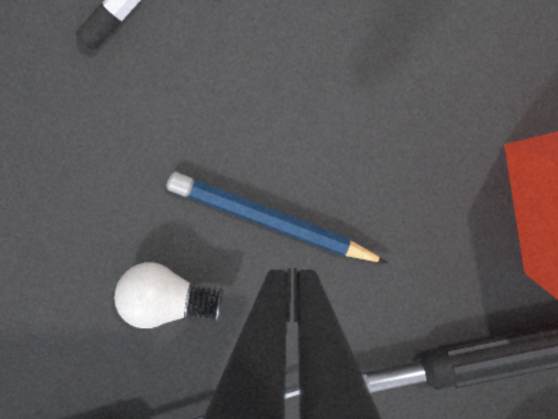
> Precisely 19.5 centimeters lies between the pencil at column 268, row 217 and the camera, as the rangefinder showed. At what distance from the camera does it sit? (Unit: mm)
195
